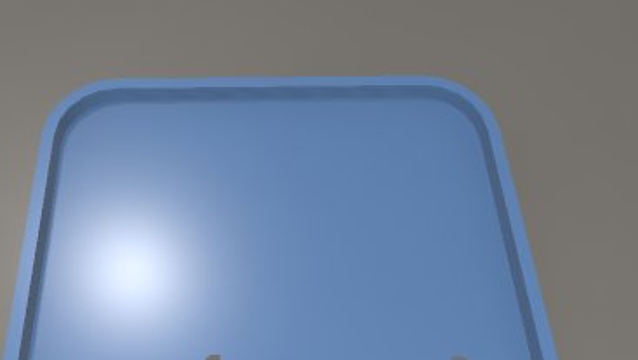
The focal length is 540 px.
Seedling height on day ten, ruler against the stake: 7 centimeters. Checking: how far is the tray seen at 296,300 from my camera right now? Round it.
Approximately 18 centimeters.

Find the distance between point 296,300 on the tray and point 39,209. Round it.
Close to 10 centimeters.

